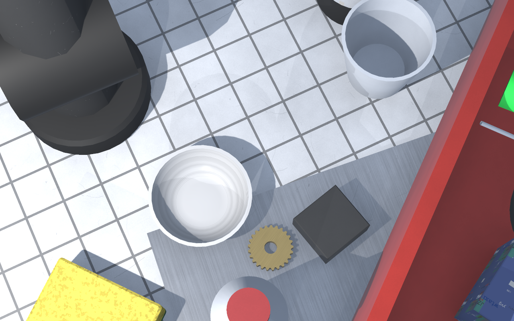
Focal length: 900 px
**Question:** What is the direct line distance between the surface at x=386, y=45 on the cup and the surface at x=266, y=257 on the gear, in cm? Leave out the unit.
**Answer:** 22.2

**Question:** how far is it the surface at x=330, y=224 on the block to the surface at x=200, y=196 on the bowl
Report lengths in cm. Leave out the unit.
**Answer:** 11.6

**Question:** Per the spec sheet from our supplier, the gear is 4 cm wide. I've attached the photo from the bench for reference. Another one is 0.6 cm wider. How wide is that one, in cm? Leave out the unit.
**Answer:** 4.6

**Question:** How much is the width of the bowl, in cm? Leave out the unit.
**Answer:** 9.3

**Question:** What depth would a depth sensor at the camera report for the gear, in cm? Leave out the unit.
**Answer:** 81.7

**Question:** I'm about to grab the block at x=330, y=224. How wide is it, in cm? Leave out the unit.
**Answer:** 5.2

